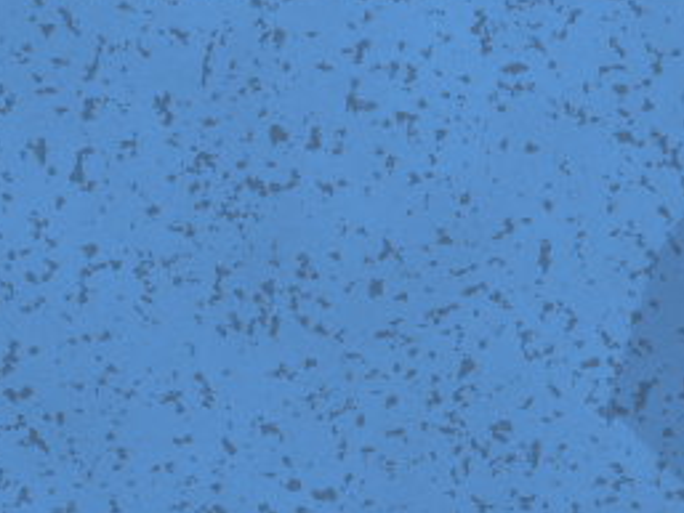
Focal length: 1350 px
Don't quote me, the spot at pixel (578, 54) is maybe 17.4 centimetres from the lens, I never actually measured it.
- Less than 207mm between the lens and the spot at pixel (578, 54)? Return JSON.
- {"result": true}
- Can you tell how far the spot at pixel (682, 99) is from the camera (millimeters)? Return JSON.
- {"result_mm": 150}
